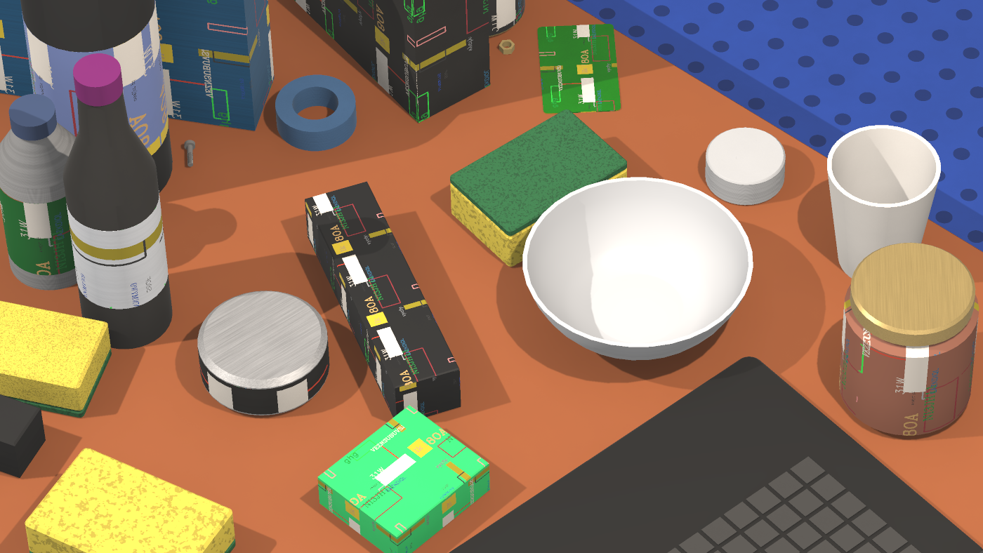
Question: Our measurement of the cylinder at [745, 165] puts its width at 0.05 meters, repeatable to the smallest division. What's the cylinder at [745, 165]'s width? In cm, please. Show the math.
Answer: True size = 5.0 cm (as stated)
Answer: 5.0 cm
